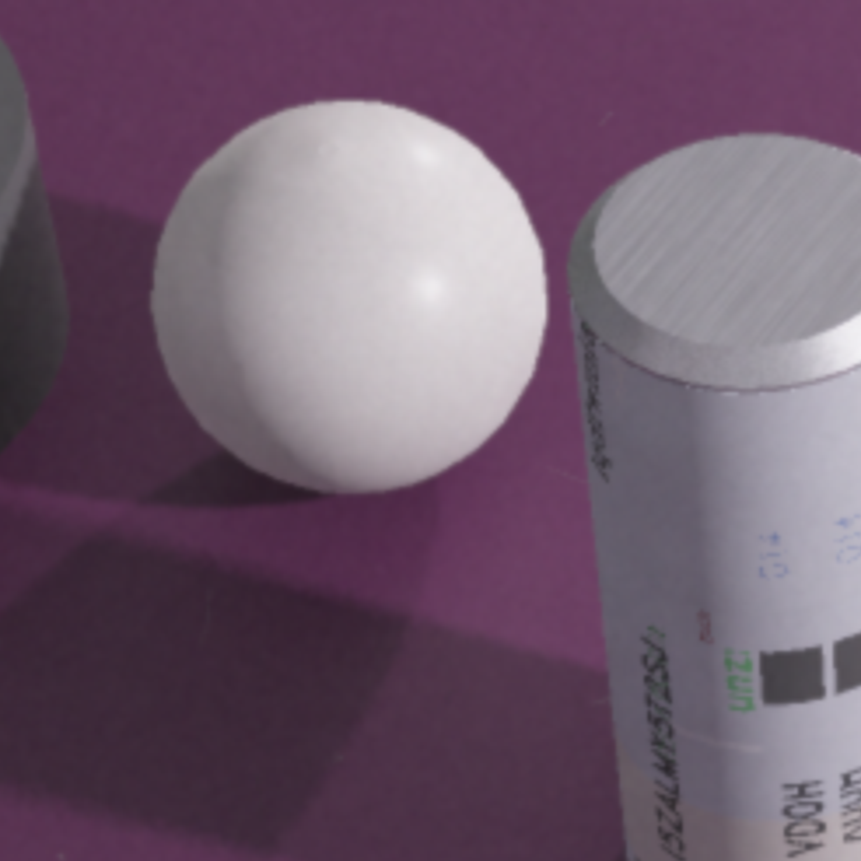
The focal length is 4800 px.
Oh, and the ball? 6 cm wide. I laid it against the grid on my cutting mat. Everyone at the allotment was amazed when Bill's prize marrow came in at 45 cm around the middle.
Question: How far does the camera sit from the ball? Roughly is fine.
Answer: 73 cm

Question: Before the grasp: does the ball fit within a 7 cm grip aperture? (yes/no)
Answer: yes

